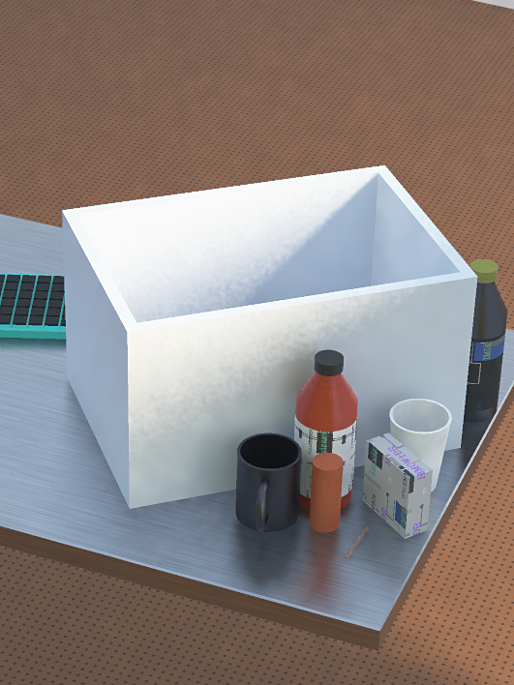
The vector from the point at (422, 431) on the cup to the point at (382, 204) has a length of 0.29 metres.
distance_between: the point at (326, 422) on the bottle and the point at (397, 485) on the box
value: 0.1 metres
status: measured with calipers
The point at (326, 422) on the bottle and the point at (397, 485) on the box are 0.1 metres apart.
